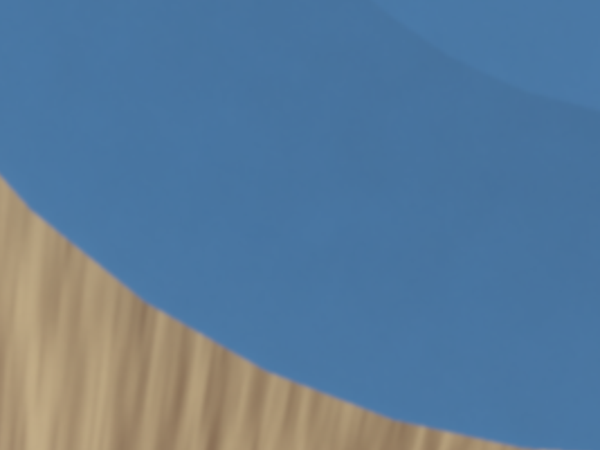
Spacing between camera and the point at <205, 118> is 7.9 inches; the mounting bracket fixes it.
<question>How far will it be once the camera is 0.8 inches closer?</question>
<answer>7.1 inches</answer>
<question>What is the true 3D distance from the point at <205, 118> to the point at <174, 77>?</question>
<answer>0.3 inches</answer>
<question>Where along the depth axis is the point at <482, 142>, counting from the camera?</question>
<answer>8.2 inches</answer>
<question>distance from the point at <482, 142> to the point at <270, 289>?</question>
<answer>1.5 inches</answer>
